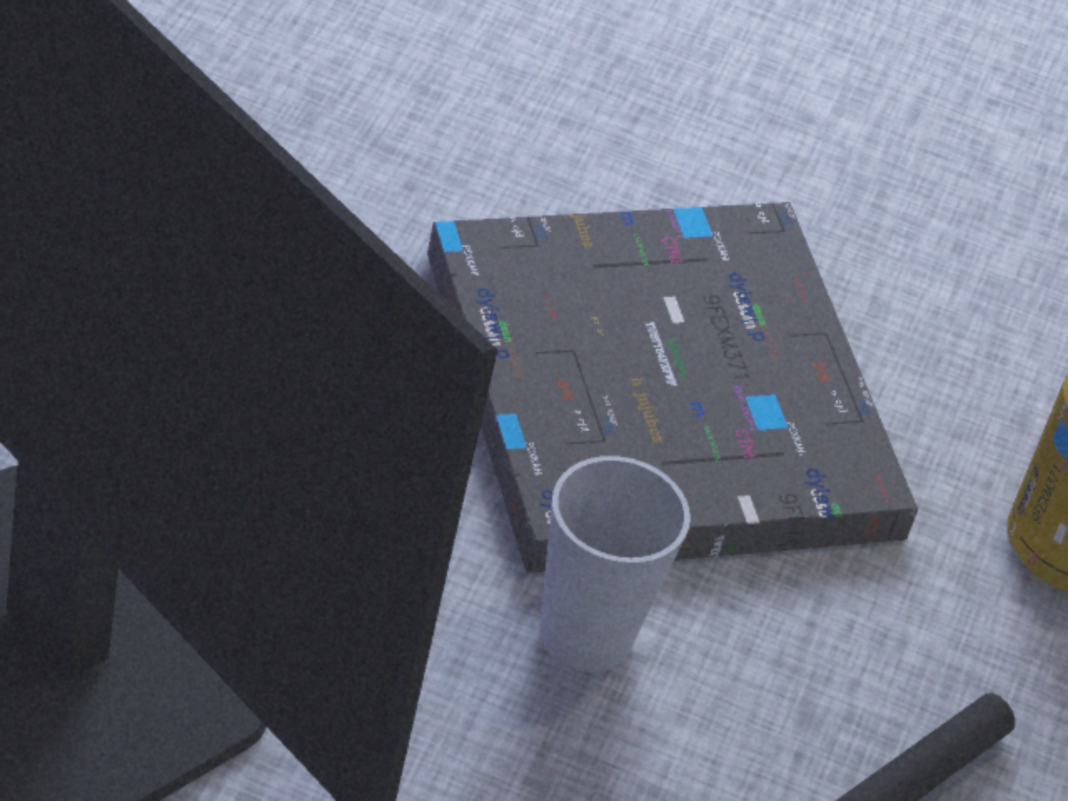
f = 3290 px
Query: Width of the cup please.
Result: Approximately 0.06 metres.
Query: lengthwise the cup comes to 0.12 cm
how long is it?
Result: I think there's been a mix-up: it looks like 0.12 metres, not 0.12 cm.
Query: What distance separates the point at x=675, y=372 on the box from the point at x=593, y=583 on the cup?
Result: Approximately 0.22 metres.
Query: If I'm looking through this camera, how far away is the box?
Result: Approximately 1.88 metres.
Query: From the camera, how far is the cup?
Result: Approximately 1.69 metres.
